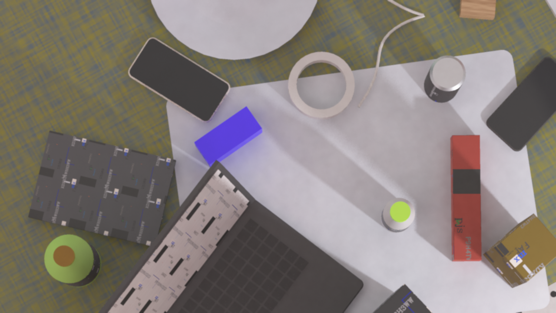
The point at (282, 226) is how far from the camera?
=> 310 cm
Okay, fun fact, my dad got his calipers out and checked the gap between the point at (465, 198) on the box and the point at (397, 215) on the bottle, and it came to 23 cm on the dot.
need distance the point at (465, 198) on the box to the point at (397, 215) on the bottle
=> 23 cm
